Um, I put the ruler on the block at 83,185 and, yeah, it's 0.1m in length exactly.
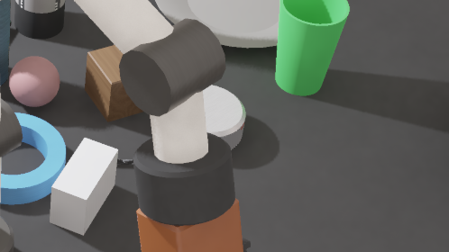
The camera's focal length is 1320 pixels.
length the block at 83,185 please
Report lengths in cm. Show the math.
Physical size = 10.0 cm (your figure)
No estimate is needed, so the answer is 10.0 cm.
